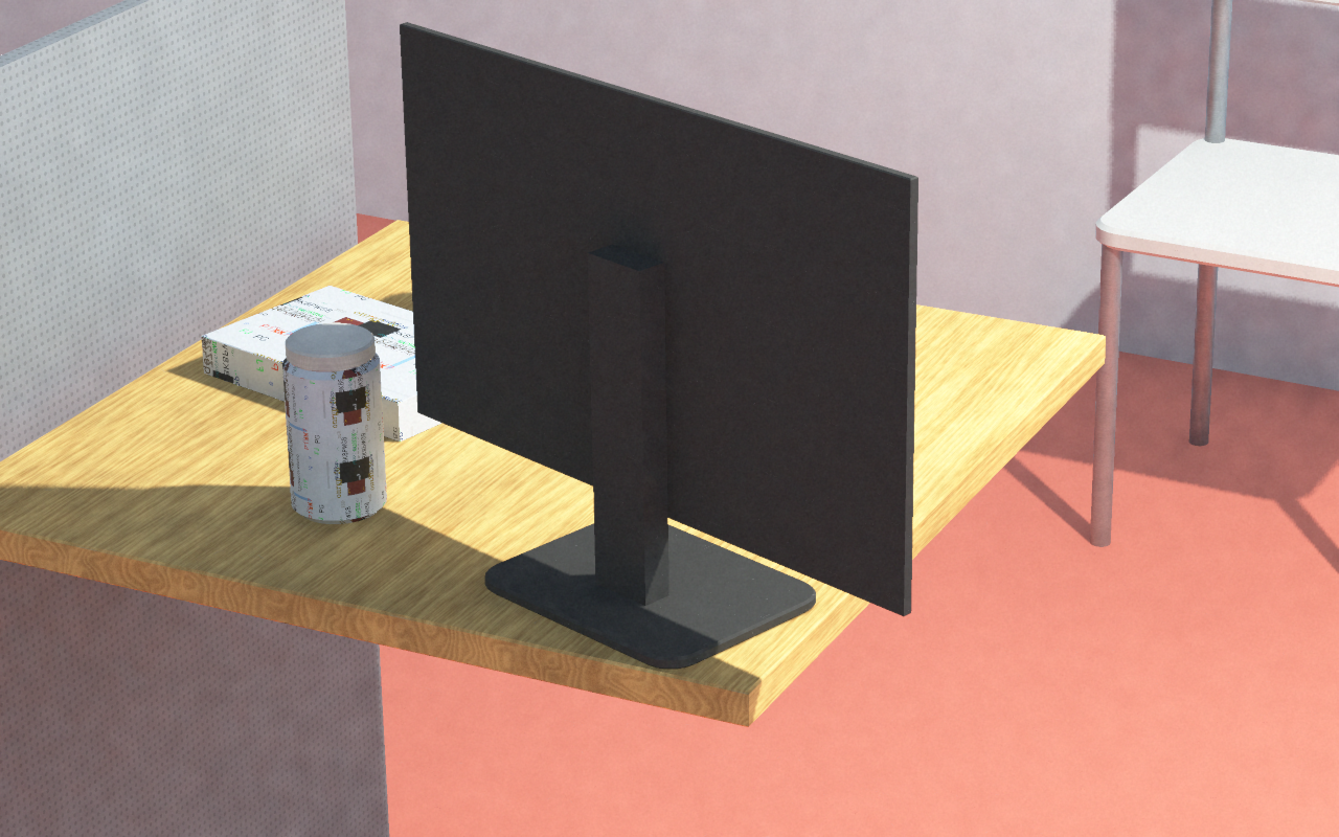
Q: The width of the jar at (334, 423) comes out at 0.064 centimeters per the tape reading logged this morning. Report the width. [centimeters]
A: About 8 centimeters, going by the photo. Is 0.064 centimeters a typo?
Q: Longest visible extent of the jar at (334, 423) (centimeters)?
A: 16 centimeters
